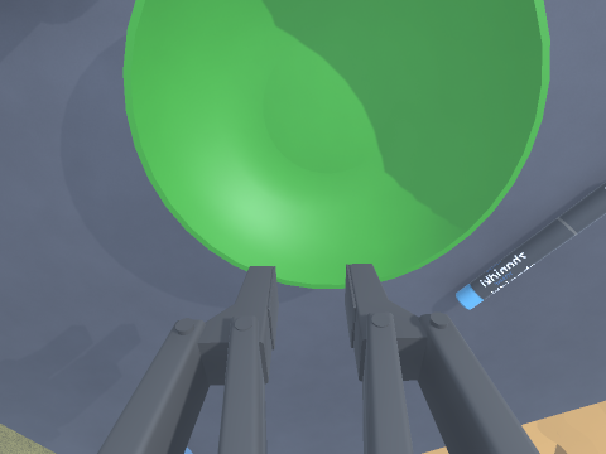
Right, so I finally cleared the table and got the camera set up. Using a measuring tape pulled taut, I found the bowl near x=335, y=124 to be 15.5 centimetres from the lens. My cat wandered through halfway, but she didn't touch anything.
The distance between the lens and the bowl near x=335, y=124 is 15.5 centimetres.
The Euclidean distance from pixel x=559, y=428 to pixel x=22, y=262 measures 49.5 centimetres.
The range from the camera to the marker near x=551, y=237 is 17.6 centimetres.
